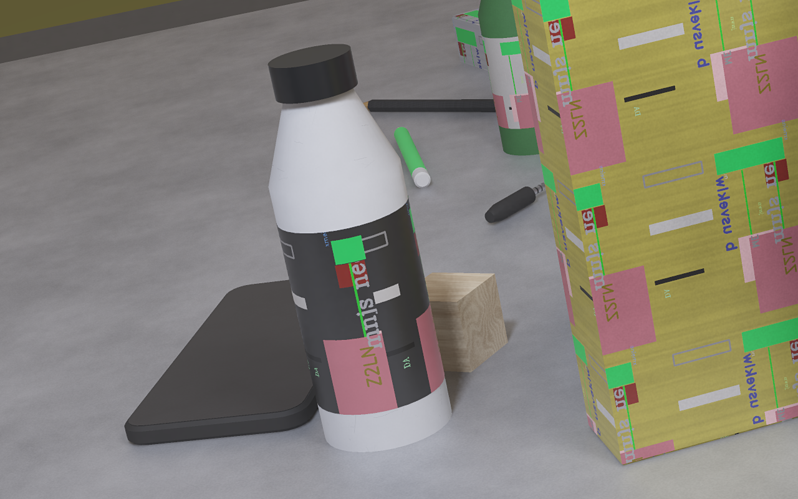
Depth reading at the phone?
0.808 m.
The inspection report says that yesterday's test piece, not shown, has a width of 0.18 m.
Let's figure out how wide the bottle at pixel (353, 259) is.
0.048 m.
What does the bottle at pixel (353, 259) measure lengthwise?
0.148 m.
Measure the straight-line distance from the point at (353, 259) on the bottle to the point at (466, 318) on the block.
0.089 m.
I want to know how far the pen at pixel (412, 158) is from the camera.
1.068 m.
